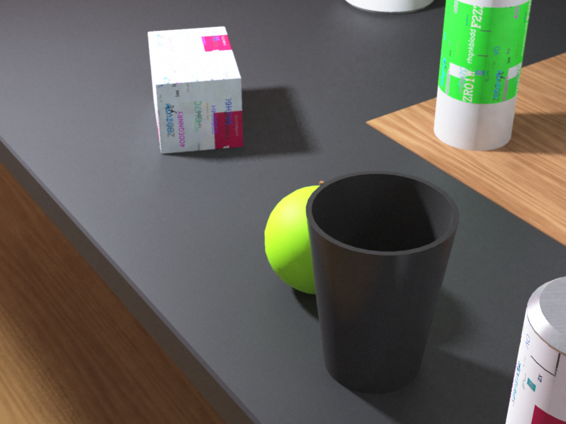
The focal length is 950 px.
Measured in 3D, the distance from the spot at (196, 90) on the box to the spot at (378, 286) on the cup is 29 cm.
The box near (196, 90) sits 70 cm from the camera.
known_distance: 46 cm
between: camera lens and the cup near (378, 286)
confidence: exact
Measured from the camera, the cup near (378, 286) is 46 cm away.
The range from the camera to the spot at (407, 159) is 72 cm.
